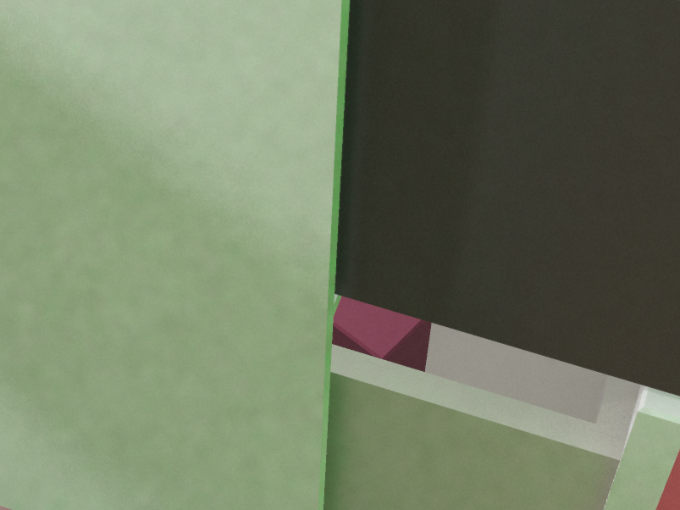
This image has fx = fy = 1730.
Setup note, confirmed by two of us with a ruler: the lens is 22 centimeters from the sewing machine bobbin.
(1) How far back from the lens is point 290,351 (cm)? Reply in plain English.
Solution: Looks like 42 centimeters.
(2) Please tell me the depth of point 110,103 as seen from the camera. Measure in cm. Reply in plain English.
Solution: It's about 36 centimeters away.
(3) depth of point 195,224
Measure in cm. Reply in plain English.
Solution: 39 centimeters, roughly.
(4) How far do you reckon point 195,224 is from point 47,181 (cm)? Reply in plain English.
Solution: Just about 4 centimeters.
